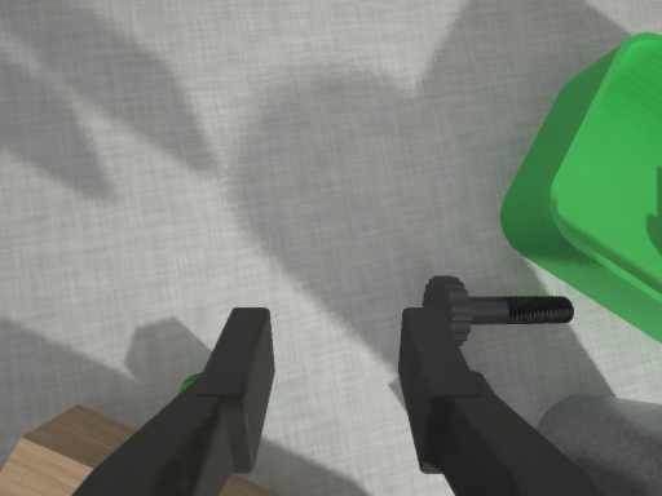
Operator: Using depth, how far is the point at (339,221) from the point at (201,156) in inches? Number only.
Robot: 2.6
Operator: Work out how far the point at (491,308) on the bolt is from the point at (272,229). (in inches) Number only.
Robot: 3.8
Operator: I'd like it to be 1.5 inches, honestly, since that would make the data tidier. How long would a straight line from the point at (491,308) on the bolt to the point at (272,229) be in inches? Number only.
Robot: 3.8
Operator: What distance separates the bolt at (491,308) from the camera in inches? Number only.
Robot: 5.9
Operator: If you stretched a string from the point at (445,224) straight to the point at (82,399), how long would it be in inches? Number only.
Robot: 6.6
